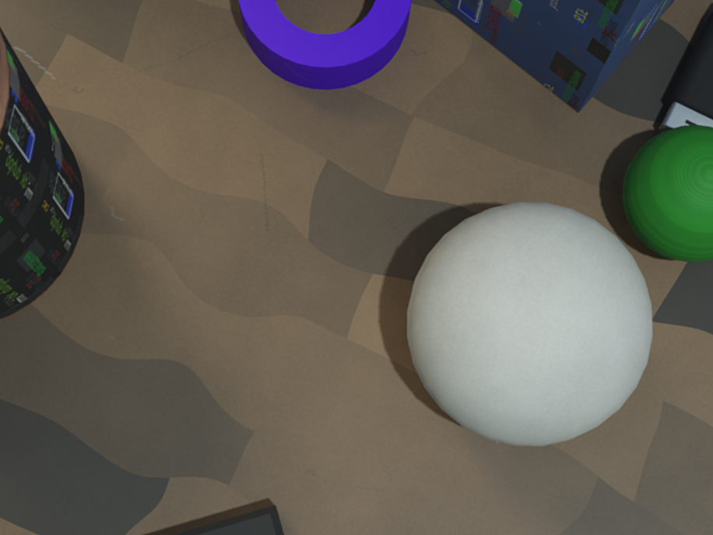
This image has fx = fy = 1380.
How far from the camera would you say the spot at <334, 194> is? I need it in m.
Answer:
0.42 meters.
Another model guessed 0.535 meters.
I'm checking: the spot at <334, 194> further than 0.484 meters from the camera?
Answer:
no
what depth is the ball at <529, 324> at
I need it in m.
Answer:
It's about 0.345 meters away.
